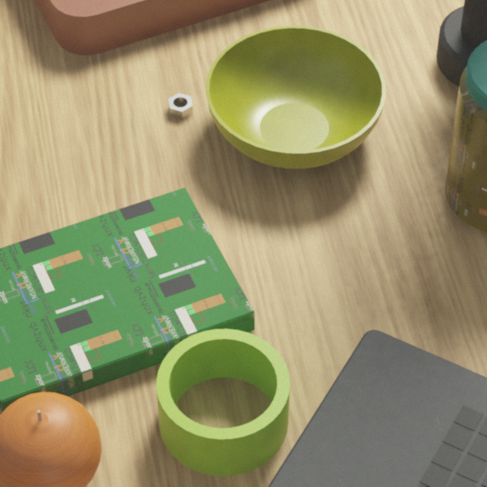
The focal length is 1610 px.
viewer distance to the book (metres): 1.21
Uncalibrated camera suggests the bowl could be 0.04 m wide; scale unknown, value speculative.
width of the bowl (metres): 0.15
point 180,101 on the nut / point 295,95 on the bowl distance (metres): 0.1
